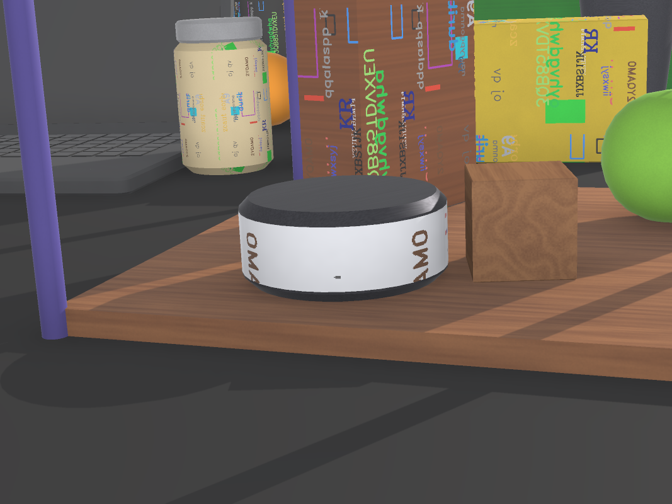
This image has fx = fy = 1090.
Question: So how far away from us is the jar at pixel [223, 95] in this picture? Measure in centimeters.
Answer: Approximately 74.8 cm.

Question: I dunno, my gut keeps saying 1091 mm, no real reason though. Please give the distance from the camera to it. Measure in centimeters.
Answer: It's roughly 74.8 cm from the lens.

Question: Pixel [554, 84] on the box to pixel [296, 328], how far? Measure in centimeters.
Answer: approx 41.4 cm

